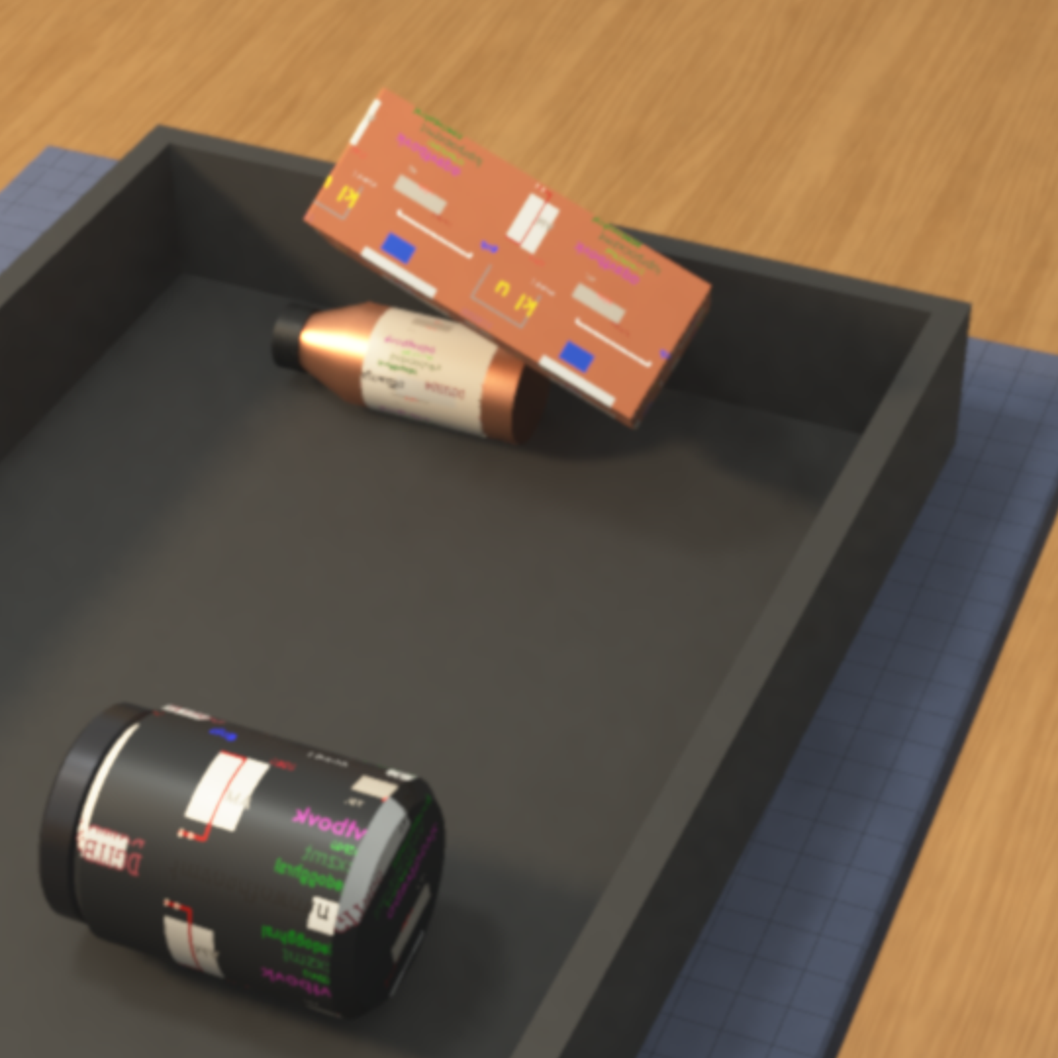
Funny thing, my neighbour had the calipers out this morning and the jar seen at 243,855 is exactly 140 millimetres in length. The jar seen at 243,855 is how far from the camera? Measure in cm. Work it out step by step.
Actual size: about 14.0 cm (from the question)
Edges: (52, 791), (432, 914)
Size in the image = sqrt((432 - 52)^2 + (914 - 791)^2) = 399 px
Focal length: about 2760 px
Depth = focal length * actual size / size in the image = 2760 * 14.0 / 399 = 96.8 cm
